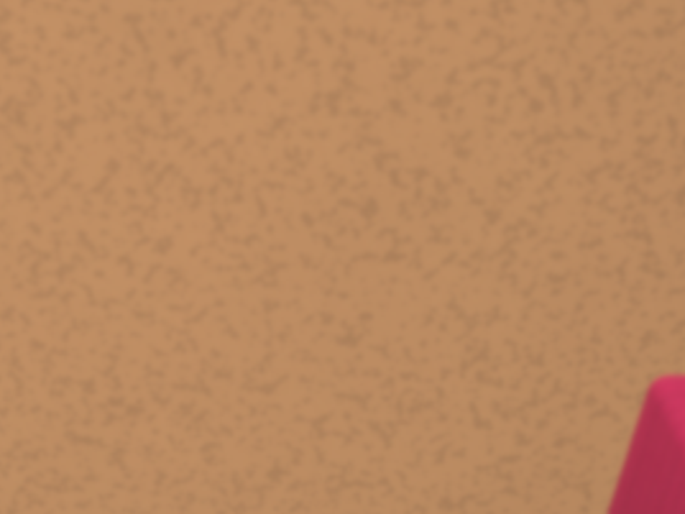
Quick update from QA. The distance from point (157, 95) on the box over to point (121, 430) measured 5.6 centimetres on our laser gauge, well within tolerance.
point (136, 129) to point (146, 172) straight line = 0.7 centimetres.
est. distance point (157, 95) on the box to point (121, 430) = 5.6 centimetres.
